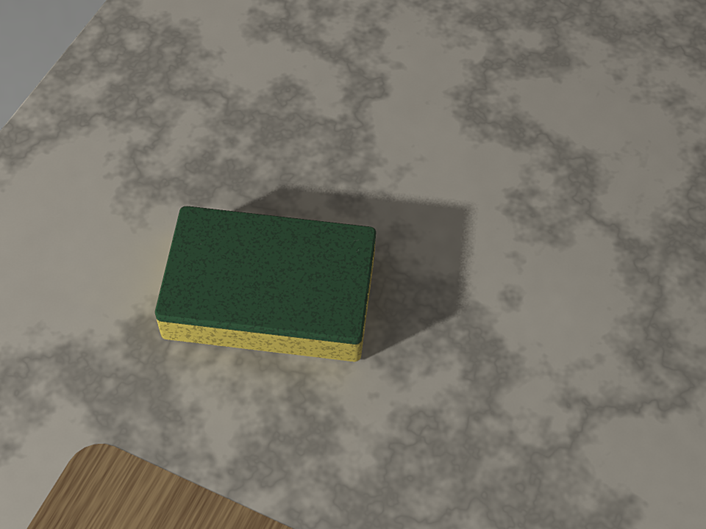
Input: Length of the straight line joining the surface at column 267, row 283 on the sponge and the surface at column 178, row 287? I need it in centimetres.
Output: 4.3cm
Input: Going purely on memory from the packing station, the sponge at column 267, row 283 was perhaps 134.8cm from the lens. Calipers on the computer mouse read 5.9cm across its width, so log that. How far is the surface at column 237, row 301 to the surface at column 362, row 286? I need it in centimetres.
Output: 6cm
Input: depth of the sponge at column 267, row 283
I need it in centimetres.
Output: 54cm
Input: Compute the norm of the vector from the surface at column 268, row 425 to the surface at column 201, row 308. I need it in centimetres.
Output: 6.3cm
